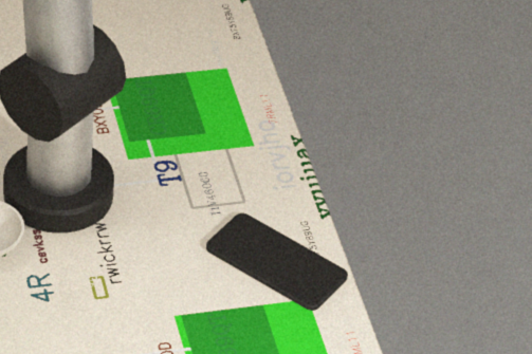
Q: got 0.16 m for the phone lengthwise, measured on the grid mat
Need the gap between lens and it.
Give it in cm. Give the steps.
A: True size: about 16.0 cm (as stated)
Edge pixels: (221, 229), (333, 293)
Size in pixels = sqrt((333 - 221)^2 + (293 - 229)^2) = 129 px
Focal length: about 2240 px
Depth = focal length * true size / size in pixels = 2240 * 16.0 / 129 = 277.8 cm
